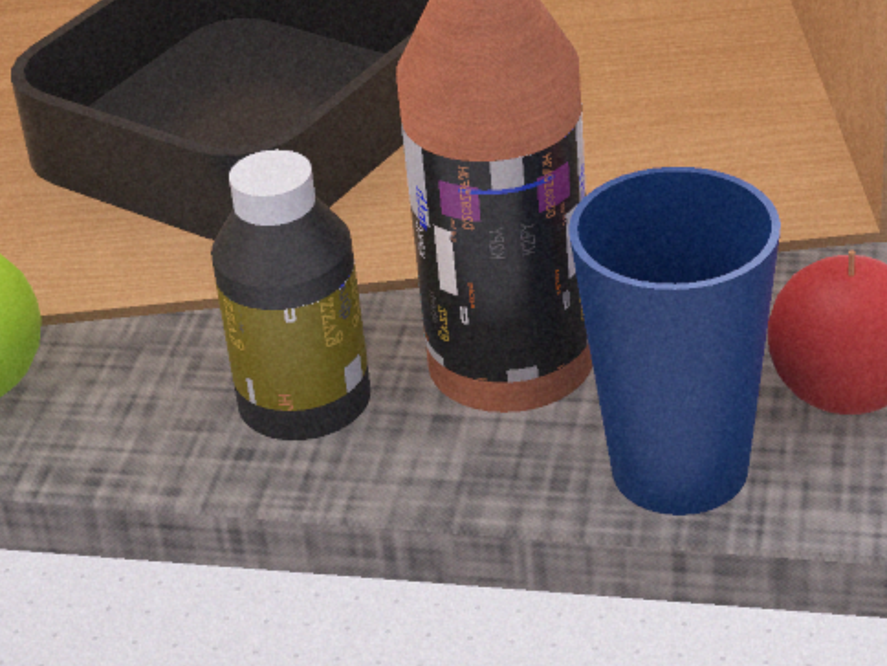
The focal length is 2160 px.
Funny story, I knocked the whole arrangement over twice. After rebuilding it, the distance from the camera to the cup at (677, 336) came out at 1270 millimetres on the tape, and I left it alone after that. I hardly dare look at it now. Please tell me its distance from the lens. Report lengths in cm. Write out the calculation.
Distance ≈ 127.0 cm (as stated)
No estimate is needed, so the answer is 127.0 cm.
